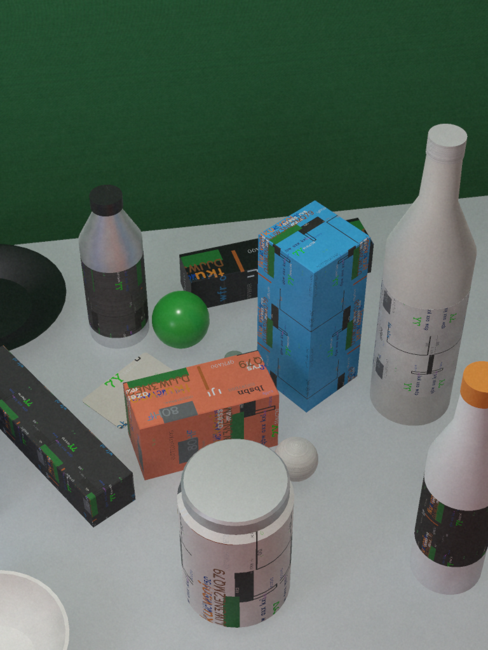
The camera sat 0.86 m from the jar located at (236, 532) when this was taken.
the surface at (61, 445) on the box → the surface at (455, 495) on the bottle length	0.35 m
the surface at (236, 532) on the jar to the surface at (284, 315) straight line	0.26 m
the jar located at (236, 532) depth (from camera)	0.86 m
